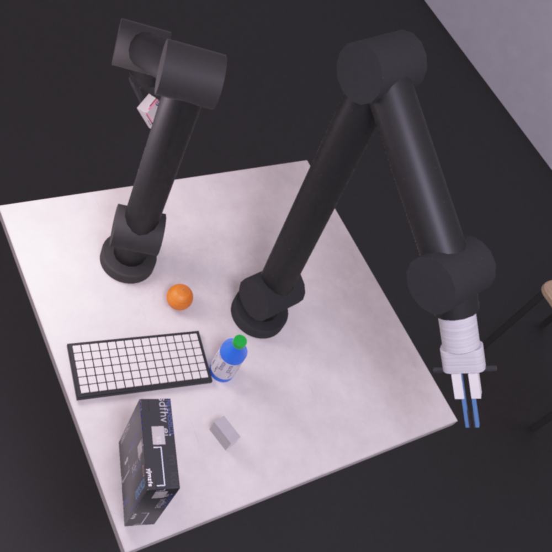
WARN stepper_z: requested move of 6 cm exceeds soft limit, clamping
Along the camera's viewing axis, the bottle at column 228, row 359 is 170 cm out.
